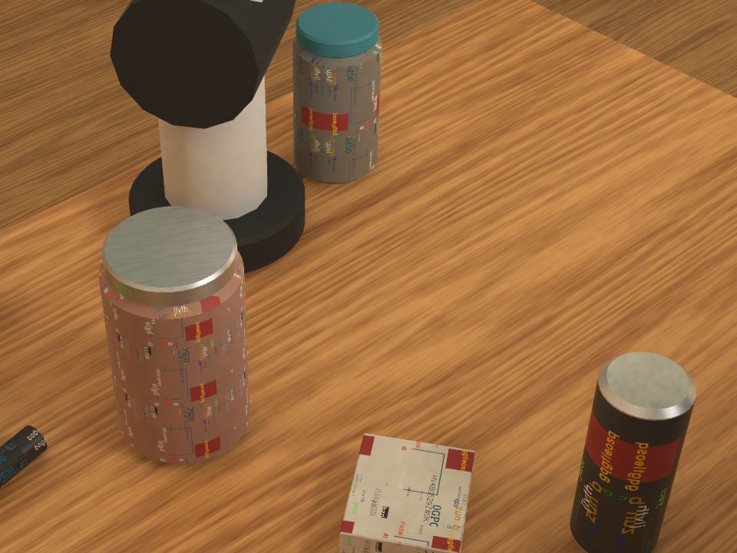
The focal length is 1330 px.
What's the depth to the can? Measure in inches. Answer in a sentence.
The camera sees the can at a depth of 29.1 inches.
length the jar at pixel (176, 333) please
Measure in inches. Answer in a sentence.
The true length of the jar at pixel (176, 333), not its pixel size, is 6.7 inches.
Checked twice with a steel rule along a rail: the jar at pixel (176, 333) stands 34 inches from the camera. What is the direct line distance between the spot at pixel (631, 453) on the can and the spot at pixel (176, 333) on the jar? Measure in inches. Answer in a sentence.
The segment joining the spot at pixel (631, 453) on the can and the spot at pixel (176, 333) on the jar has a length of 11.5 inches.
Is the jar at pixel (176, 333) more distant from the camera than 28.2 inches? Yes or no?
Yes
